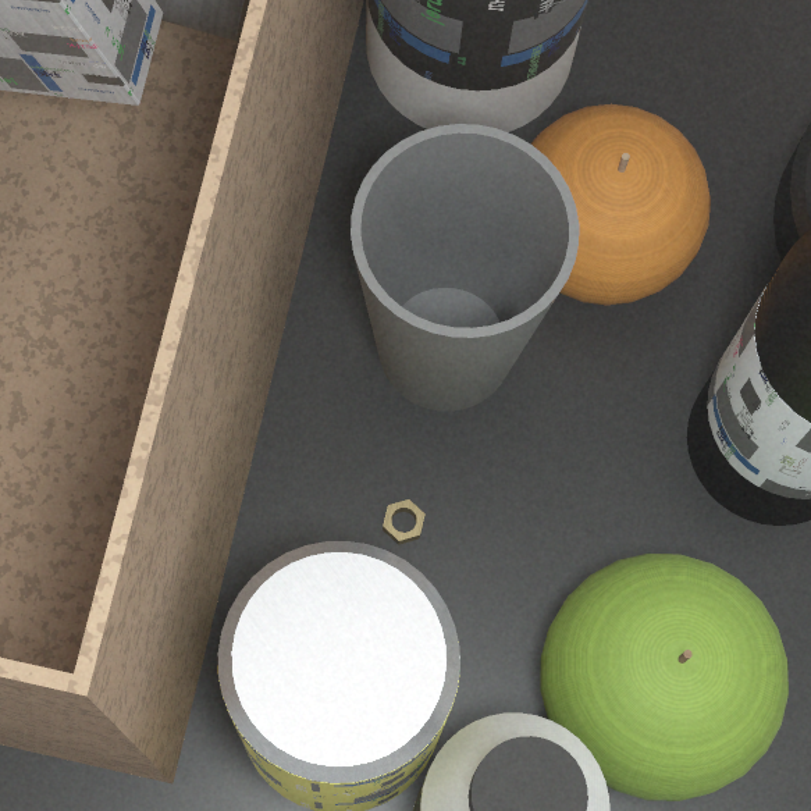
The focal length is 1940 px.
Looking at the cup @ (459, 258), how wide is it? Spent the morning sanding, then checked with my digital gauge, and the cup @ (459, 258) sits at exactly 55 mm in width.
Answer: 55 mm
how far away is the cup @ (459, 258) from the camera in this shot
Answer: About 553 mm
